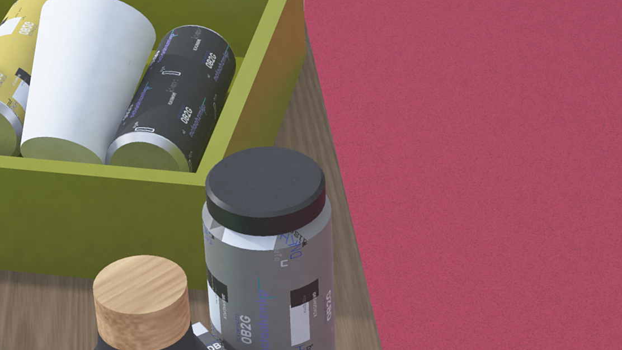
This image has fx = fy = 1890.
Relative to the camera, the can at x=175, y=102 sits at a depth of 1159 mm.
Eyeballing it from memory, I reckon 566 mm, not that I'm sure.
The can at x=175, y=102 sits 1159 mm from the camera.
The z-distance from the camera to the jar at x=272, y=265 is 924 mm.
